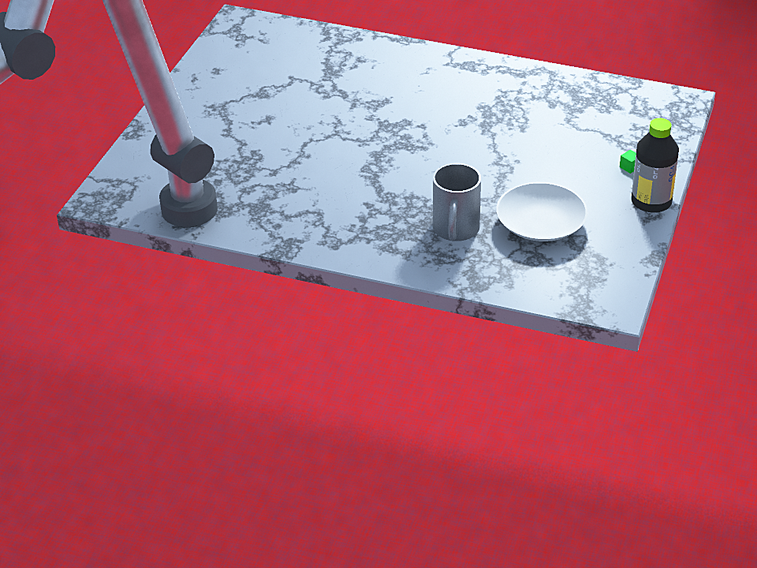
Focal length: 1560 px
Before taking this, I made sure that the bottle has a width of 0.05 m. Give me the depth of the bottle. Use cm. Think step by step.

Actual size ~ 5.0 cm, as given
Edge pixels: (634, 162), (676, 167)
Apparent size = sqrt((676 - 634)**2 + (167 - 162)**2) = 42 px
Depth = focal length * actual size / apparent size = 1560 * 5.0 / 42 = 185.7 cm
